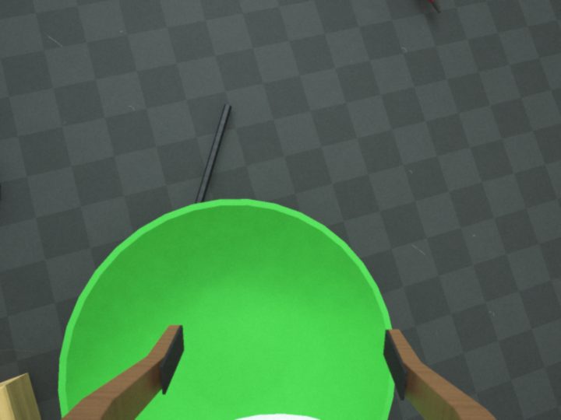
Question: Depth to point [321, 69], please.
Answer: It's 245 mm away.

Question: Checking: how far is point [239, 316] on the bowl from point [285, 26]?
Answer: Around 190 mm.

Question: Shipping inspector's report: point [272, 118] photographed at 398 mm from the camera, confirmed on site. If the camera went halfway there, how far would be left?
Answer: That comes to 199 mm.

